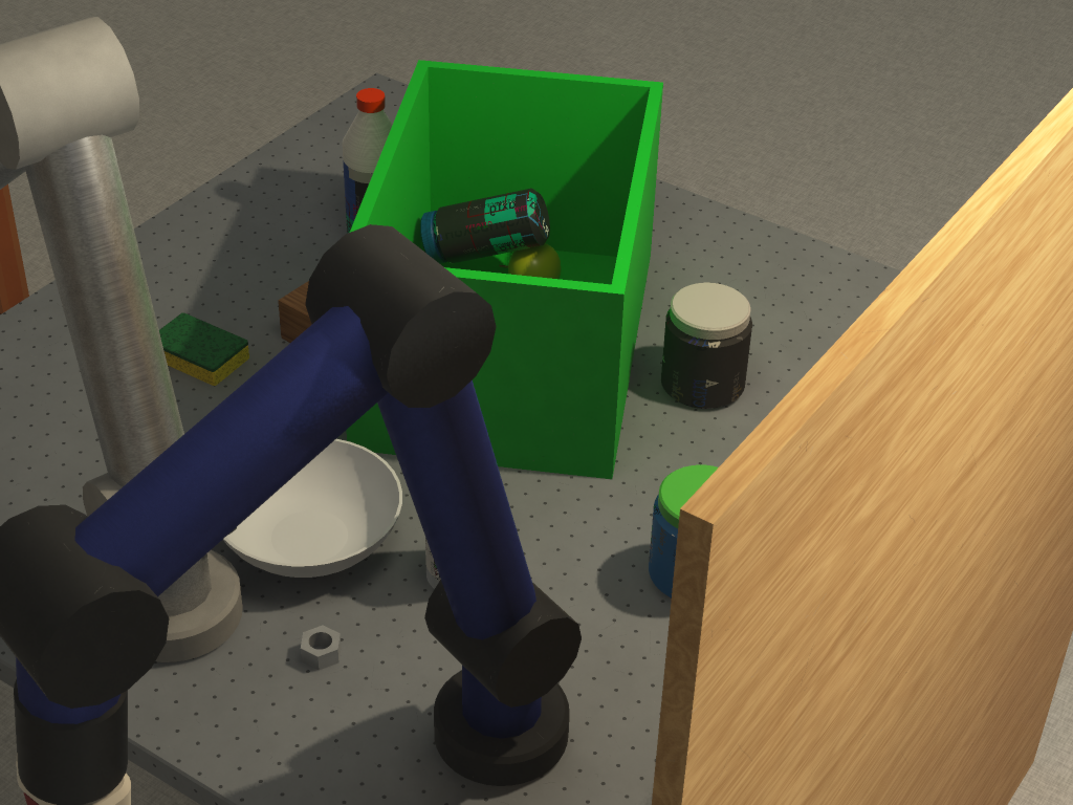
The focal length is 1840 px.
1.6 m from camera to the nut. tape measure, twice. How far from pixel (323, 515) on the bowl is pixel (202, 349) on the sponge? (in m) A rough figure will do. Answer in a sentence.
Measured in 3D, the distance from pixel (202, 349) on the sponge to pixel (323, 515) on the bowl is 0.3 m.
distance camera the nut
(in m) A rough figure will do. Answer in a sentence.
The nut has a depth from the camera of 1.6 m.
